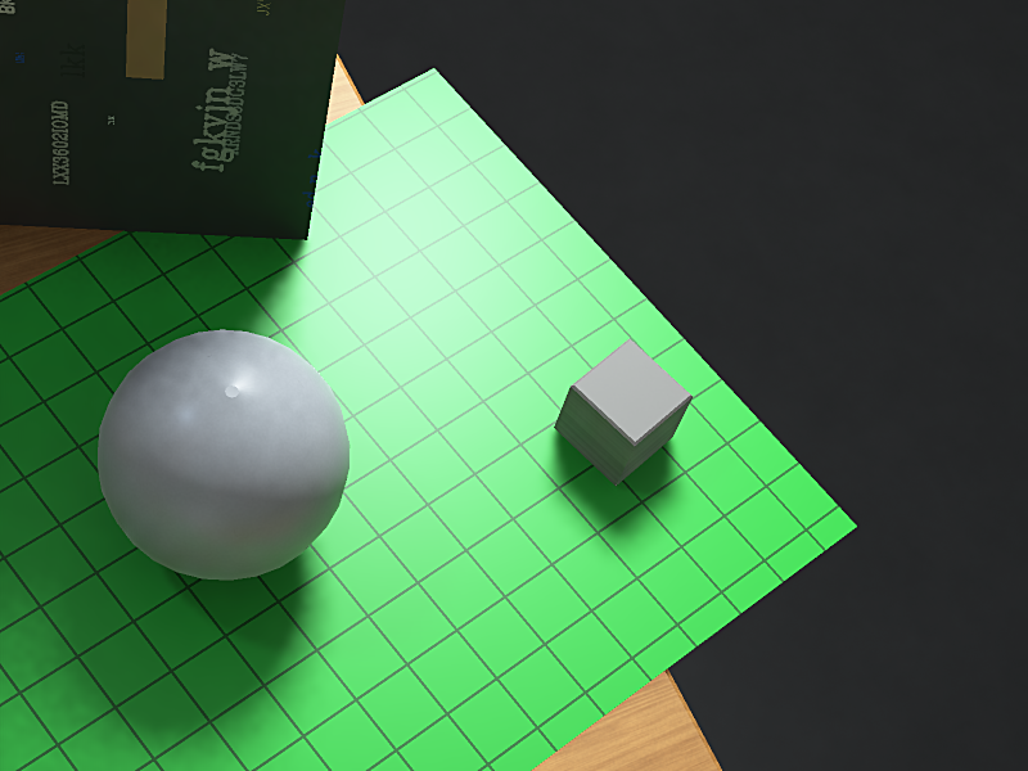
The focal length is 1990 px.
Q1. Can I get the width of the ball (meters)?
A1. About 0.065 m

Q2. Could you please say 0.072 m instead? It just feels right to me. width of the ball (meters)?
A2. About 0.065 m

